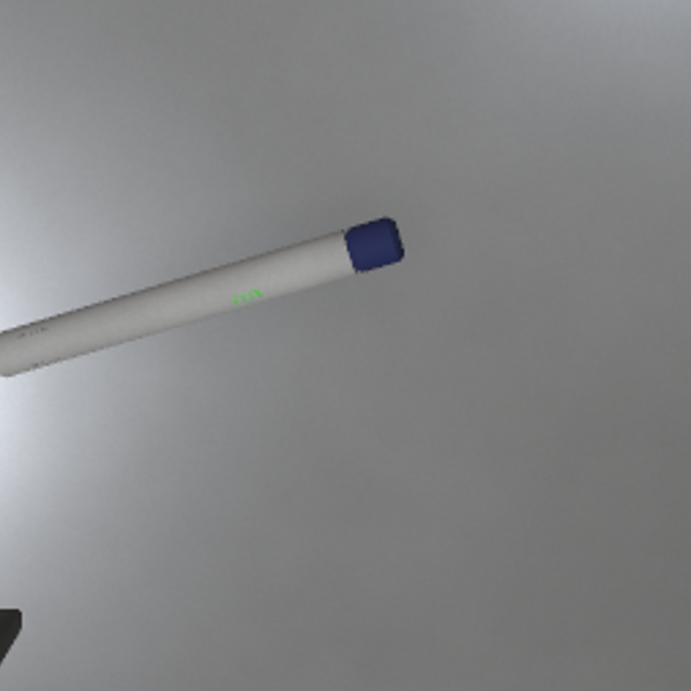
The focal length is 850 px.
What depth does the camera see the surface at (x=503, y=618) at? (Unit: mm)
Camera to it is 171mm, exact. 171mm
